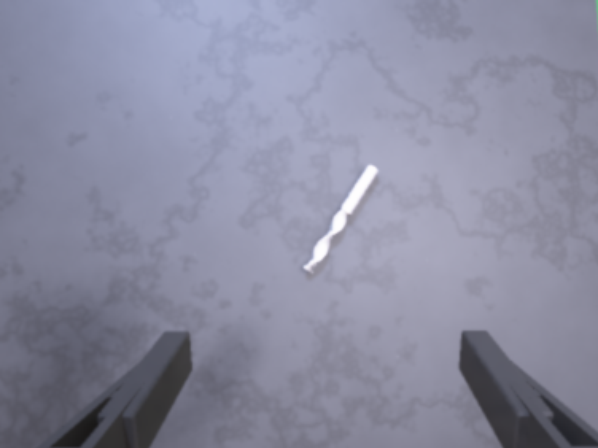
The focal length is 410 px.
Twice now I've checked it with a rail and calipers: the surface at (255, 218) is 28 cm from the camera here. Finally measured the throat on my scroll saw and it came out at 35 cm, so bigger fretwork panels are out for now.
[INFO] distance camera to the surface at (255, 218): 28 cm.
